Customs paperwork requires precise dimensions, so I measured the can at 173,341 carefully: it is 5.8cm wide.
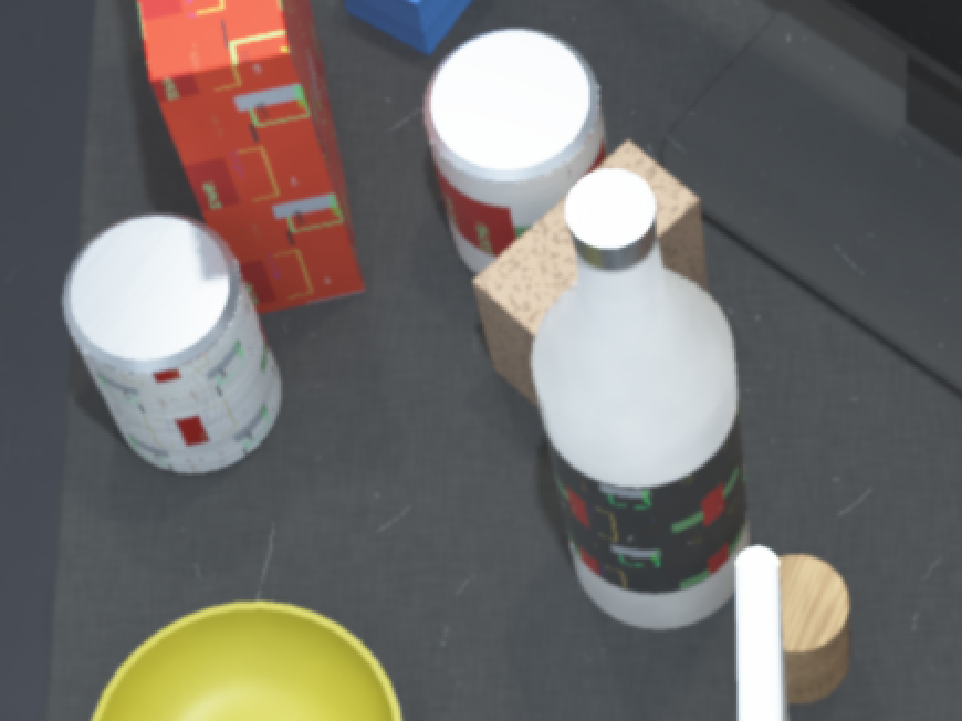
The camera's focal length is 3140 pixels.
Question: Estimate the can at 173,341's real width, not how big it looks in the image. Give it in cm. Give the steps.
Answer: Actual span = 5.8 cm (as stated)
Answer: 5.8 cm
